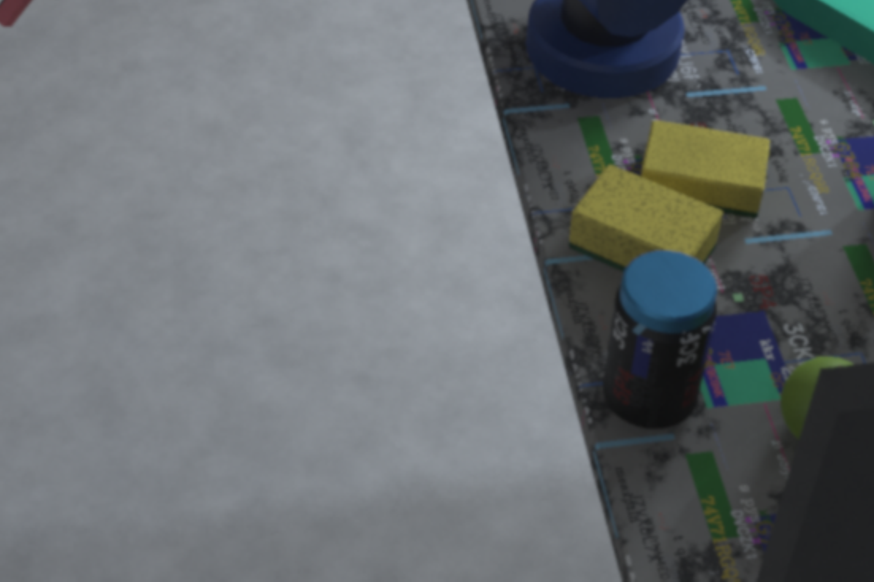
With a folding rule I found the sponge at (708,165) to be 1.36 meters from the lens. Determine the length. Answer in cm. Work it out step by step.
Depth = 136.0 cm, as given
Endpoints: (645, 159), (764, 179)
Size in the image = √((764 - 645)² + (179 - 159)²) = 121 px
Focal length ≈ 1570 px
Physical size = depth · size in the image / focal length = 136.0 · 121 / 1570 = 10.5 cm
